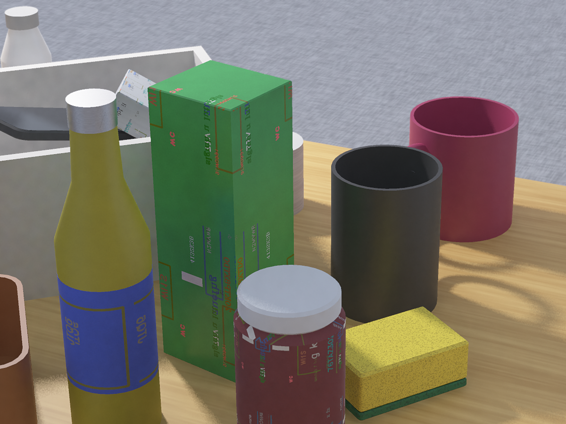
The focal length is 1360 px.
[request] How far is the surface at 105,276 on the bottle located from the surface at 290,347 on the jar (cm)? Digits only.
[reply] 12.3
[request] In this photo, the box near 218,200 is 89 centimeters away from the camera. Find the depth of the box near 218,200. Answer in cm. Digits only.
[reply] 89
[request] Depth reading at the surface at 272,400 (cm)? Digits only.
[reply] 82
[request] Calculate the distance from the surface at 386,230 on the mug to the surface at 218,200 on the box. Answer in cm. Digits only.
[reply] 14.8
